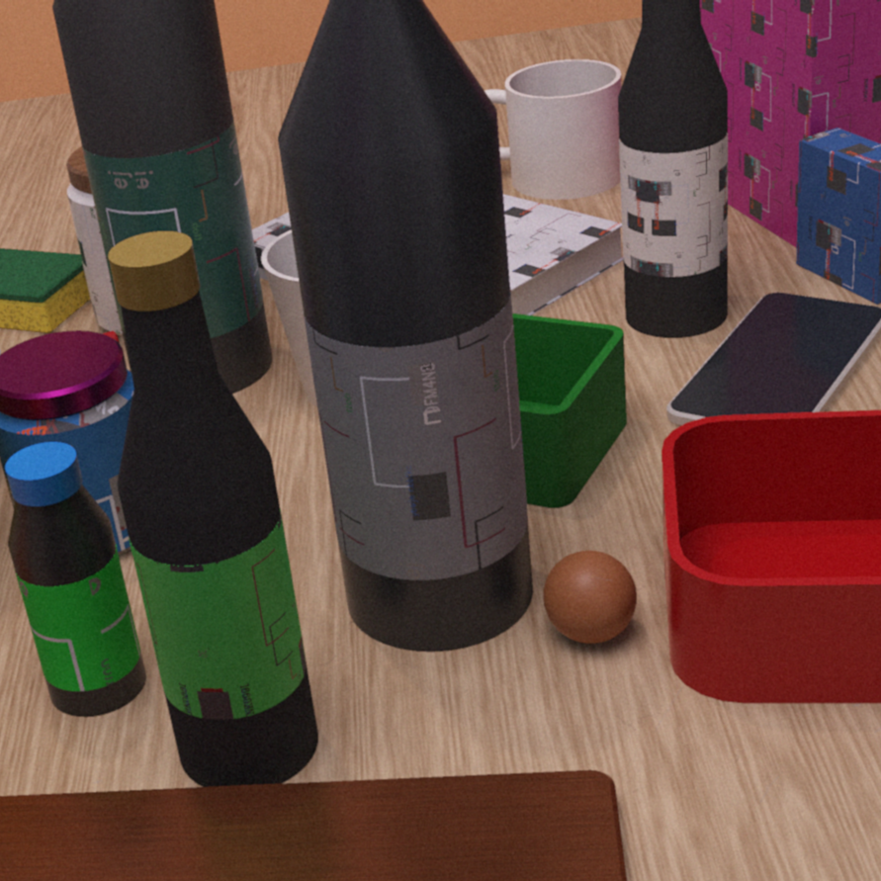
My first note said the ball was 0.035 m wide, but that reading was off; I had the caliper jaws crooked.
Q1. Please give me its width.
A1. 0.04 m or so.

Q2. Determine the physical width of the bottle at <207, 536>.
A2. About 0.058 m across.

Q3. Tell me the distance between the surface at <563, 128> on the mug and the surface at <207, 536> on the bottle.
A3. About 0.617 m.

